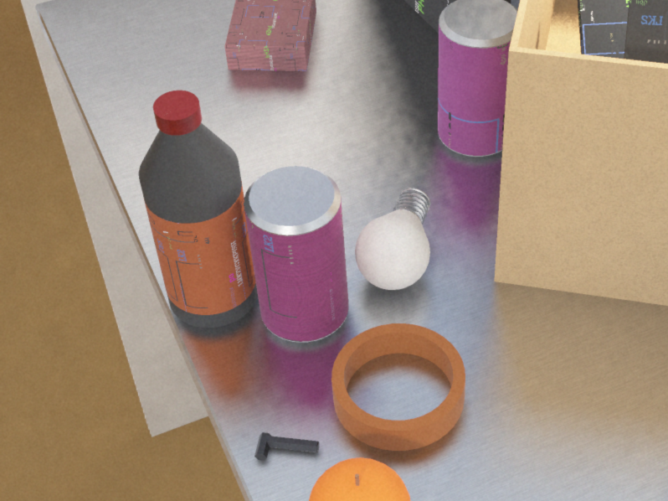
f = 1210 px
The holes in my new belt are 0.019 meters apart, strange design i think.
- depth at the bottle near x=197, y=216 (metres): 0.816
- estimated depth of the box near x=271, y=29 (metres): 1.099
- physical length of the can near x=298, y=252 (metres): 0.131
